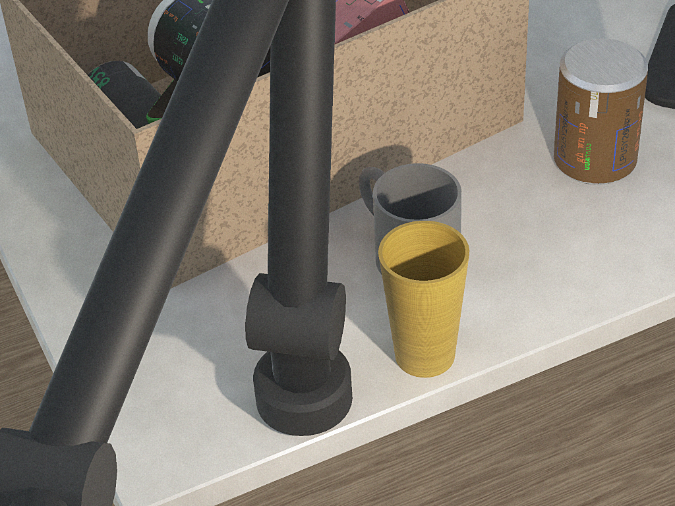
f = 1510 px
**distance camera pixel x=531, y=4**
about 153 centimetres

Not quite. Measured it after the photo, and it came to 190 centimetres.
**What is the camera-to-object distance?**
190 centimetres

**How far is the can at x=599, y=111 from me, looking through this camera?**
about 157.3 centimetres

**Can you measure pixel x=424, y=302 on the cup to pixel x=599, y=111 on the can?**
about 33.9 centimetres

